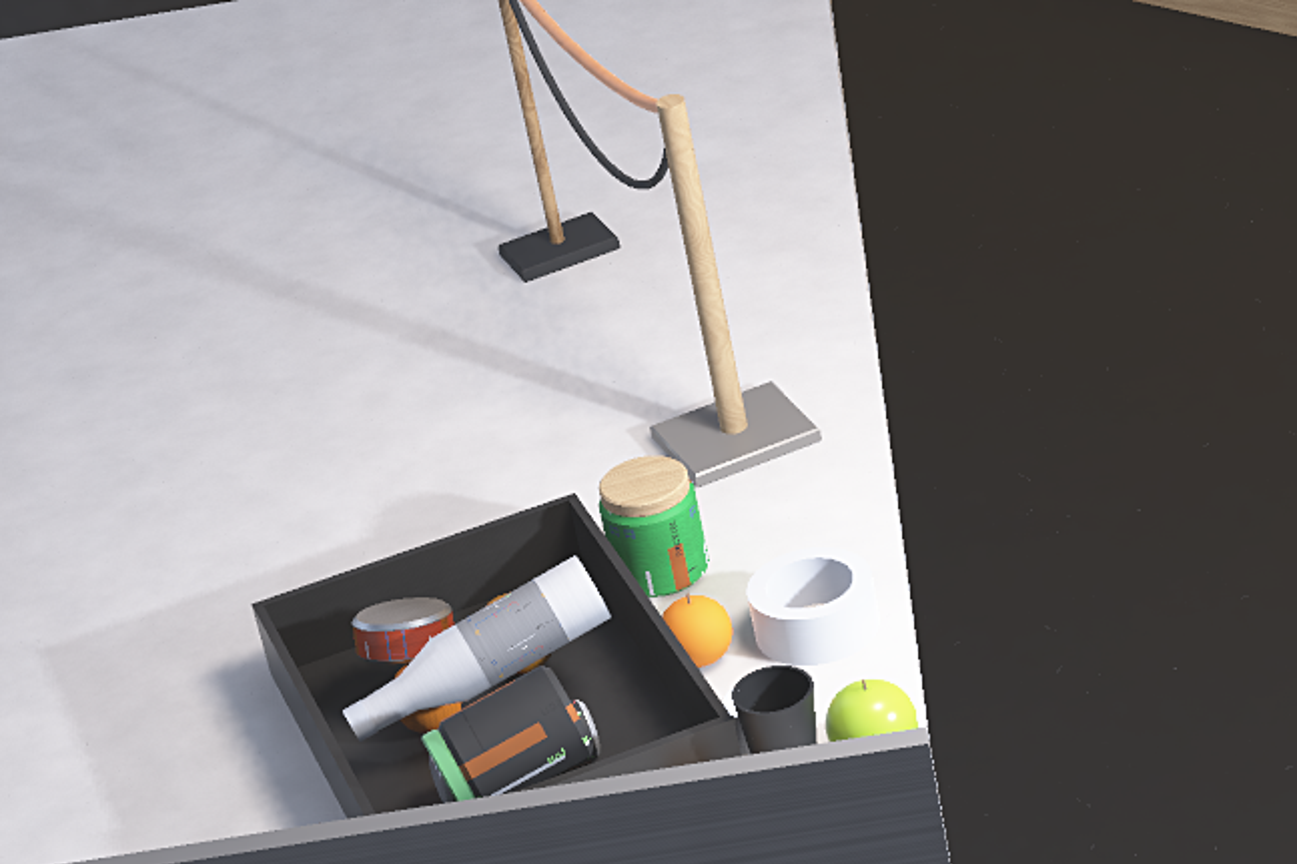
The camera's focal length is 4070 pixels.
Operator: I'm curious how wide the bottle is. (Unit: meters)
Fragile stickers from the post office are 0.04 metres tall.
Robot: 0.06
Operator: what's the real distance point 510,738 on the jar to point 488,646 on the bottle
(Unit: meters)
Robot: 0.14
